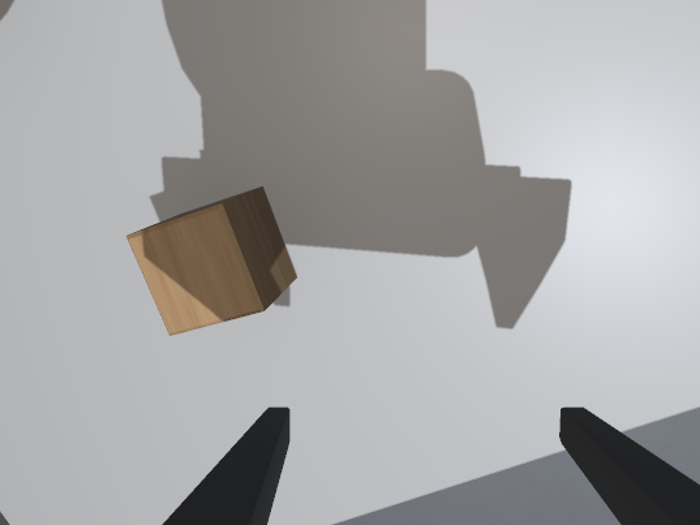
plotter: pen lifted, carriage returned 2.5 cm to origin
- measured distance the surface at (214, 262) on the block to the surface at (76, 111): 9.7 cm
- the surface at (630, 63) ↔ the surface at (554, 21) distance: 2.8 cm
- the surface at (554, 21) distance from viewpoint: 16.8 cm
